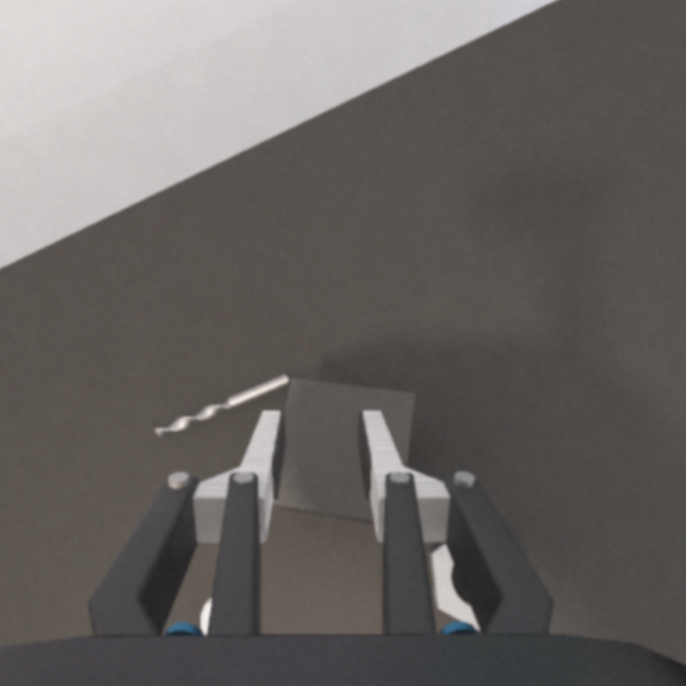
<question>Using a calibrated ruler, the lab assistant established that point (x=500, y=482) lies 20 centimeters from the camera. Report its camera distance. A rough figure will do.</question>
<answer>20 centimeters</answer>
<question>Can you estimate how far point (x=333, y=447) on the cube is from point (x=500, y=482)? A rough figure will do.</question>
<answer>7 centimeters</answer>
